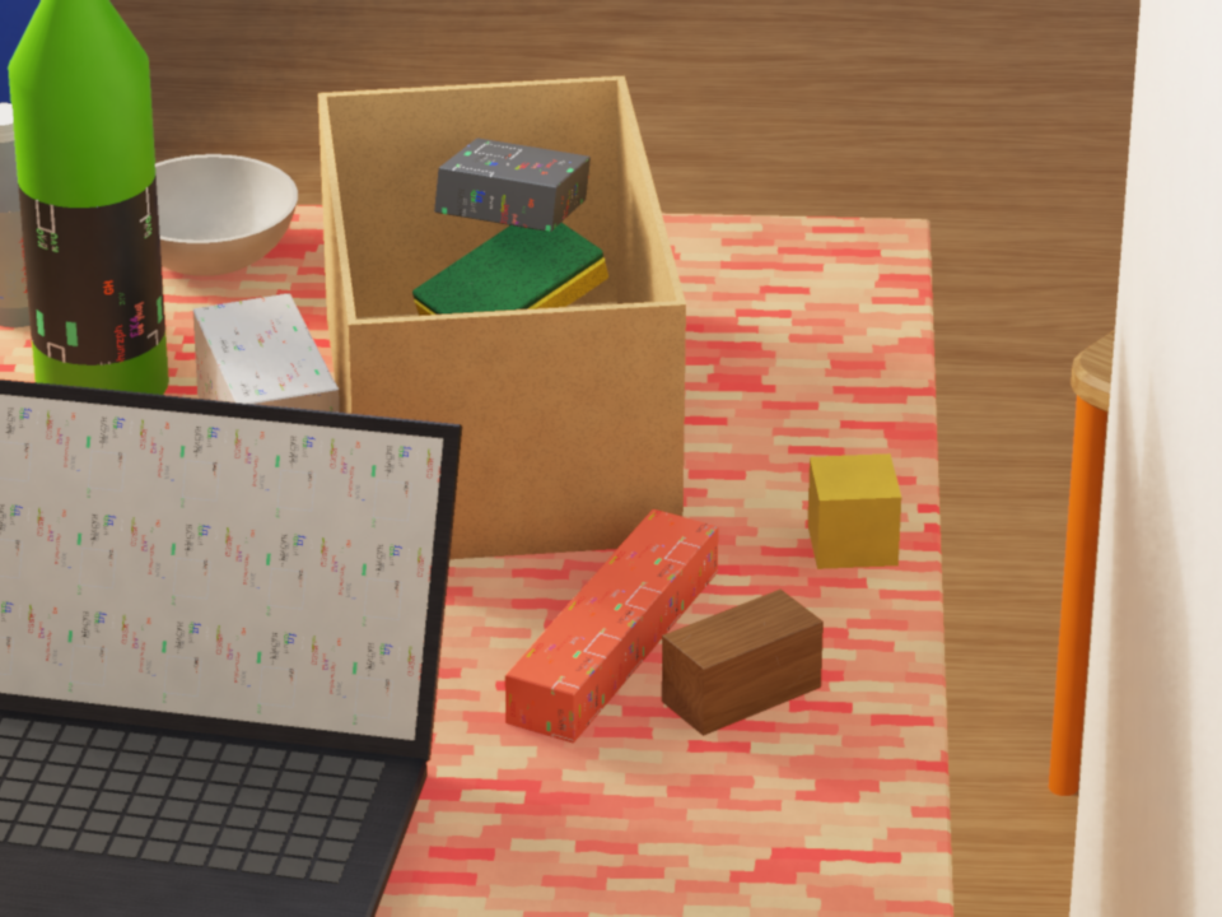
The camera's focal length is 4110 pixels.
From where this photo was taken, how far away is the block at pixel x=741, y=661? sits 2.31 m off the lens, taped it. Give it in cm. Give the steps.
Depth: about 231.0 cm (as stated)
Answer: 231.0 cm
